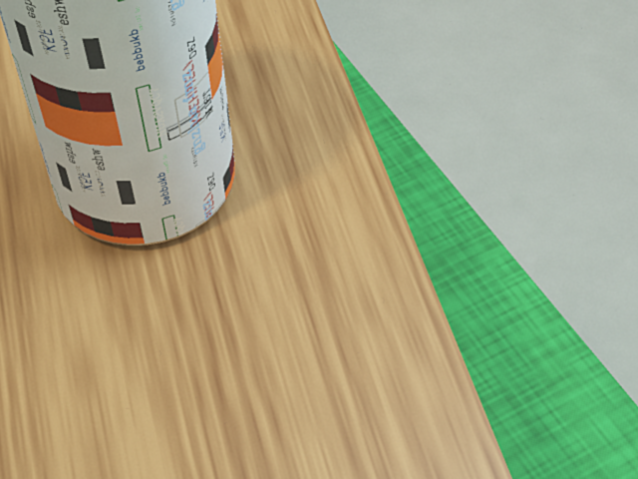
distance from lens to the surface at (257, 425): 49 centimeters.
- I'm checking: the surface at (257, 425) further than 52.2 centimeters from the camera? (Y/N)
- N
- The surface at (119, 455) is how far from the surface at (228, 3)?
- 27.5 centimeters
